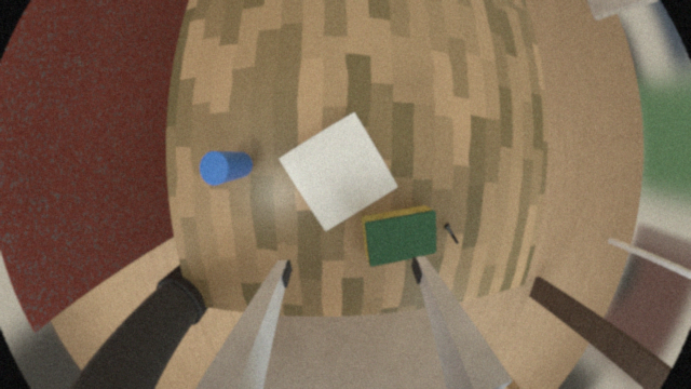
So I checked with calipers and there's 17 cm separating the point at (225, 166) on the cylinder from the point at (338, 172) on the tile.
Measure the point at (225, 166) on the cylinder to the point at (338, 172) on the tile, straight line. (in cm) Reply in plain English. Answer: The straight-line distance between the point at (225, 166) on the cylinder and the point at (338, 172) on the tile is 17 cm.
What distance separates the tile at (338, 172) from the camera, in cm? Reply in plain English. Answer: Relative to the camera, the tile at (338, 172) sits at a depth of 35.6 cm.
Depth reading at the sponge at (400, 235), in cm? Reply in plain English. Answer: Measured from the camera, the sponge at (400, 235) is 34.9 cm away.
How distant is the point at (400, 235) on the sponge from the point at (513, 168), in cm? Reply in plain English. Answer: The point at (400, 235) on the sponge and the point at (513, 168) are 29.9 cm apart.
